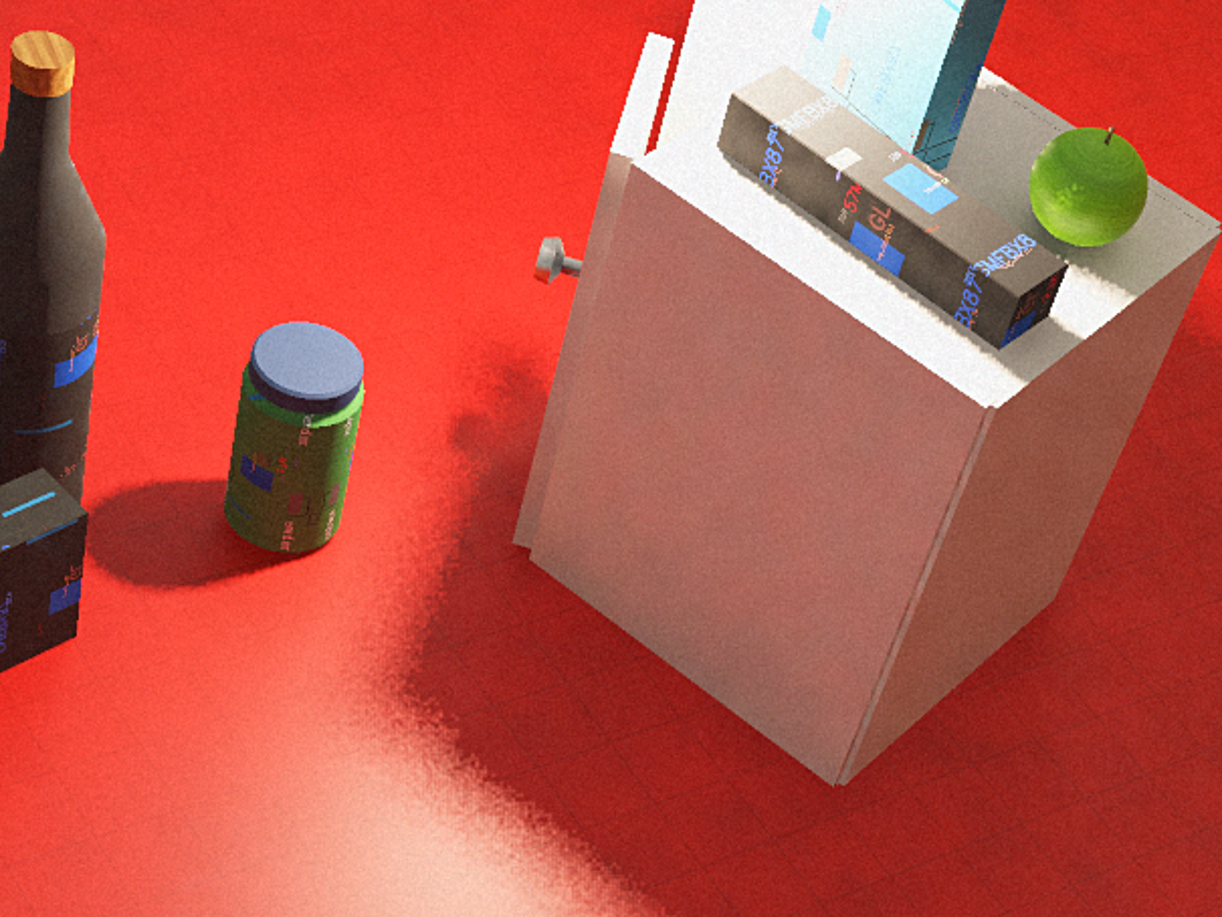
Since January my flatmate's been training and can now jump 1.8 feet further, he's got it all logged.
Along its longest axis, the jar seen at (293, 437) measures 0.4 feet.
